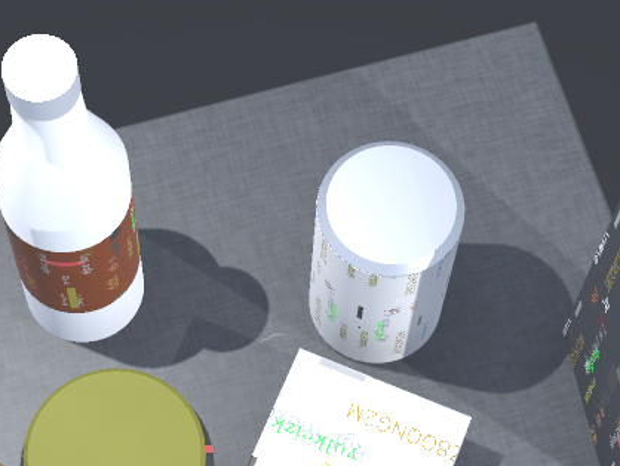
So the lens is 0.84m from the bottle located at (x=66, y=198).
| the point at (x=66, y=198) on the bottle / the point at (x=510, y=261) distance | 0.272m |
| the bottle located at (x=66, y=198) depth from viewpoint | 0.84m |
